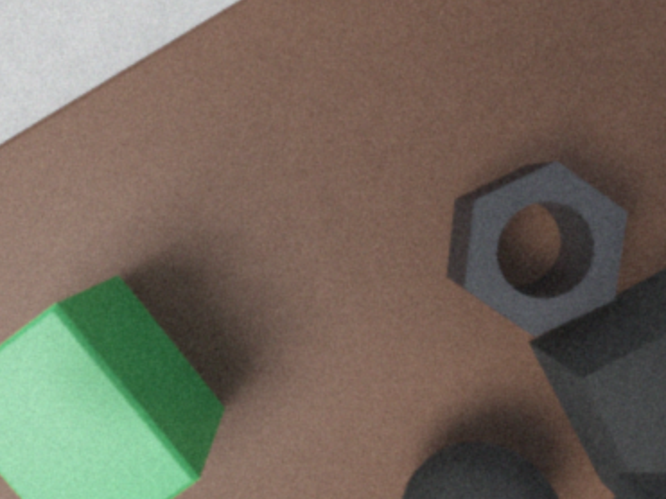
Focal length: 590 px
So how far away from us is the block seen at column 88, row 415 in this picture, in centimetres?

about 12.5 cm

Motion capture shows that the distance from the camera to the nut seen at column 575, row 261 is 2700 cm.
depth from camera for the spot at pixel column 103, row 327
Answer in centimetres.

about 13.6 cm

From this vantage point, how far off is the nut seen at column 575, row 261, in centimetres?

I think there's been a mix-up: it looks like 16.1 cm, not 2700 cm.

